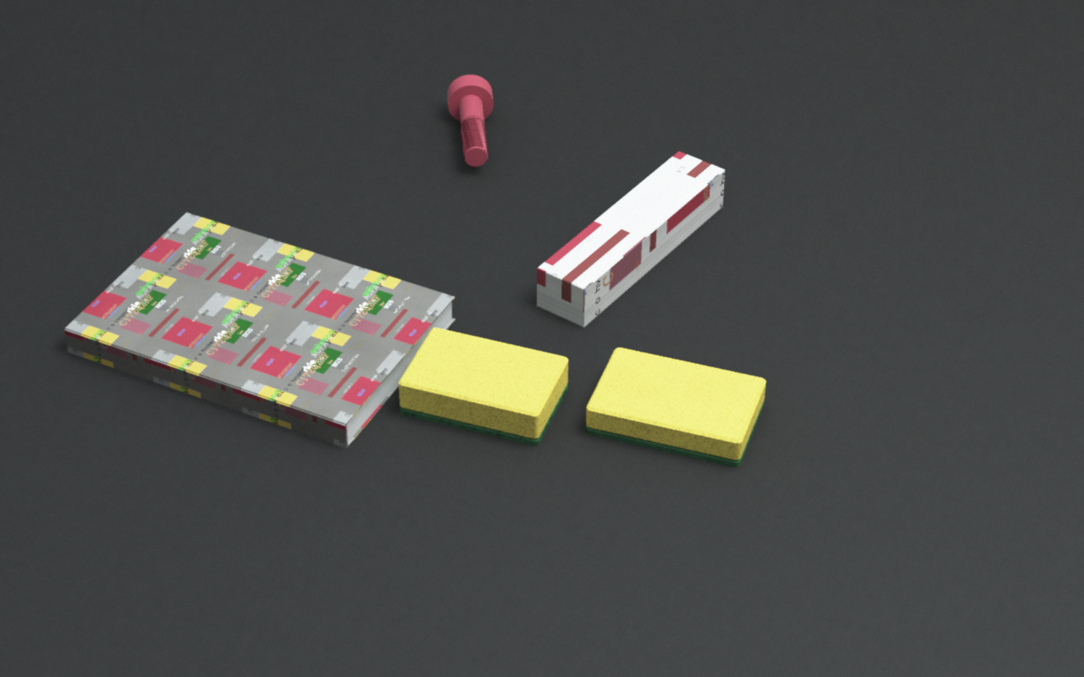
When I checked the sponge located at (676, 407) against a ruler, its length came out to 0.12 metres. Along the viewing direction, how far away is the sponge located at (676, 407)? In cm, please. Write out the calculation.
Actual size ≈ 12.0 cm (given)
Edge pixels: (595, 388), (755, 424)
Size in the image = sqrt((755 - 595)^2 + (424 - 388)^2) = 164 px
Focal length ≈ 2330 px
Distance = focal length * actual size / size in the image = 2330 * 12.0 / 164 = 170.5 cm
